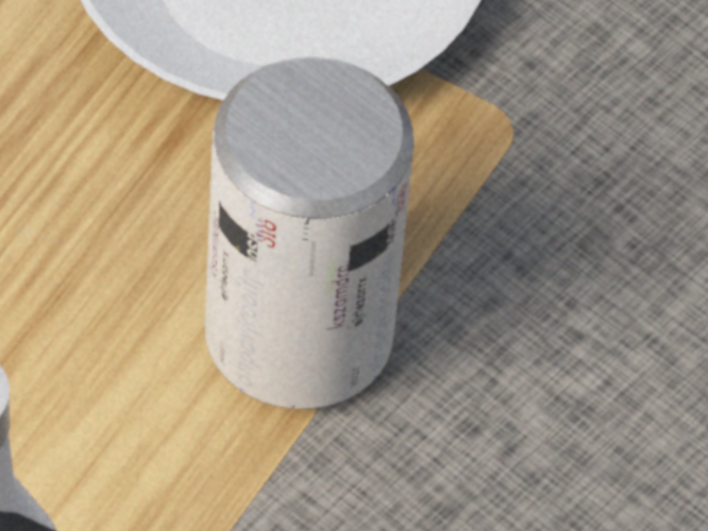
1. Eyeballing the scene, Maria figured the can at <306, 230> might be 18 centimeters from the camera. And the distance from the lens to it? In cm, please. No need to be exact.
138 centimeters
